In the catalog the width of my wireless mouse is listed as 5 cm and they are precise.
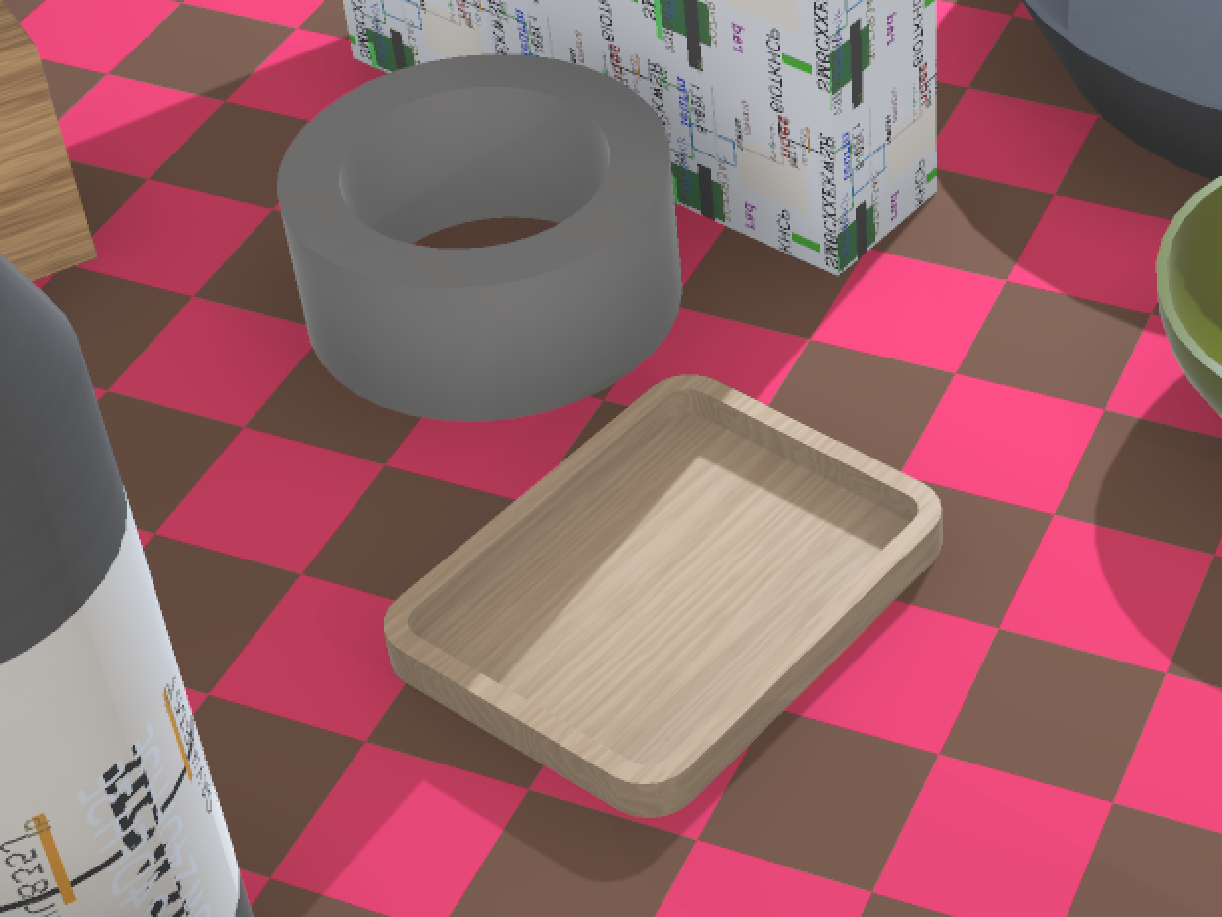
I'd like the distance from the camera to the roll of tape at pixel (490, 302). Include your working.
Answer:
Actual size ≈ 10.5 cm
Edges: (292, 257), (674, 218)
Size in pixels = √((674 − 292)² + (257 − 218)²) = 384 px
Focal length ≈ 2580 px
Depth = focal length × actual size / size in pixels = 2580 × 10.5 / 384 = 70.5 cm
